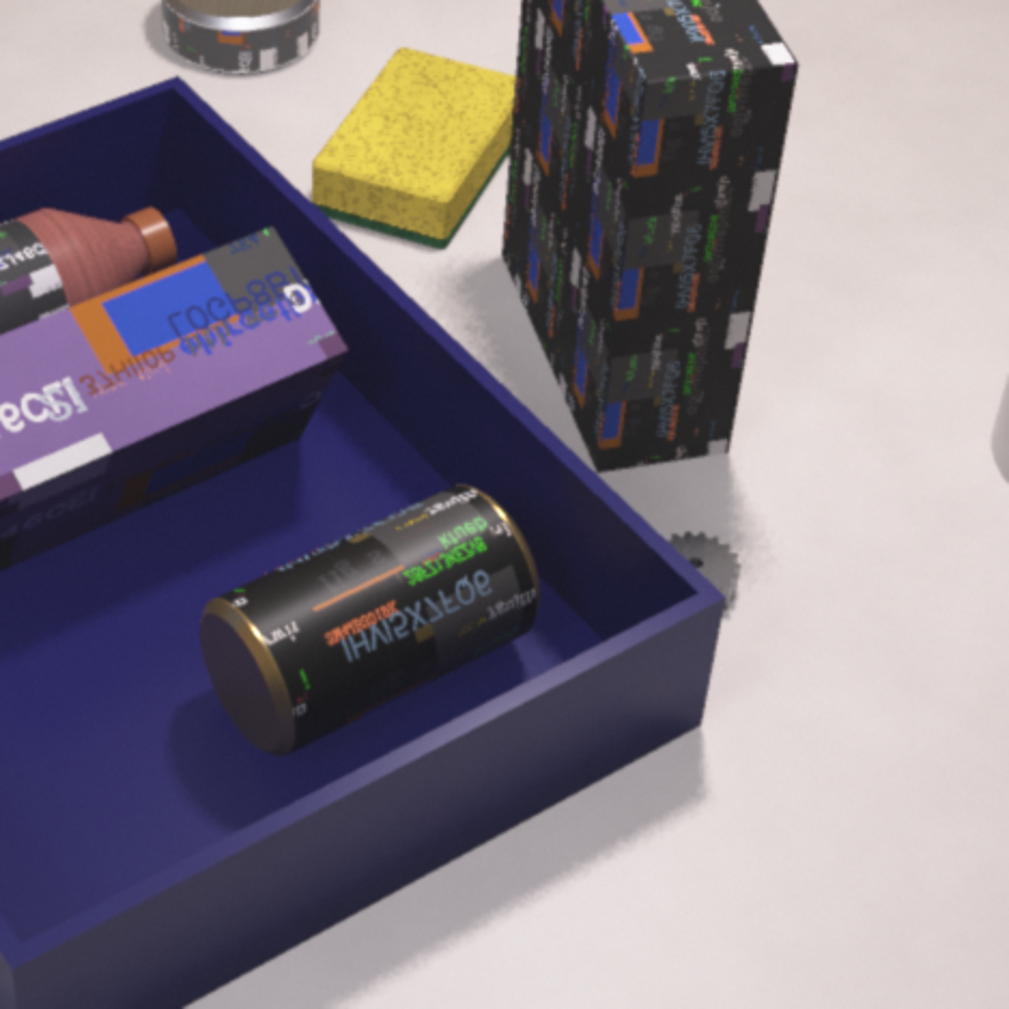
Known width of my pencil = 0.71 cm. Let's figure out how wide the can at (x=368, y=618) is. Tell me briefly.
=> The width across the can at (x=368, y=618) works out to 6.4 cm.
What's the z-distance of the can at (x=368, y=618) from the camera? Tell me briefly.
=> Relative to the camera, the can at (x=368, y=618) sits at a depth of 87.4 cm.
